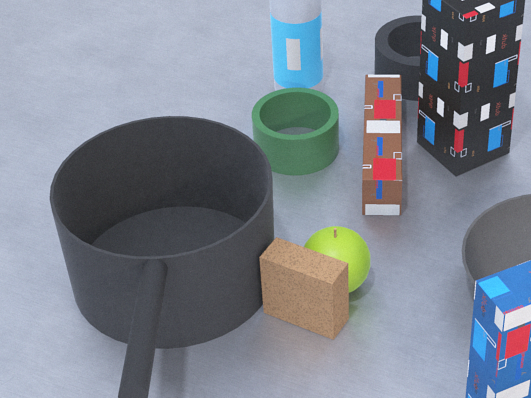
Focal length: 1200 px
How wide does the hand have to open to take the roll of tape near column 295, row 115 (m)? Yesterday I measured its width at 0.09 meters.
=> 0.09 meters.
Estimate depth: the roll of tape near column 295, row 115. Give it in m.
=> 1.328 meters.
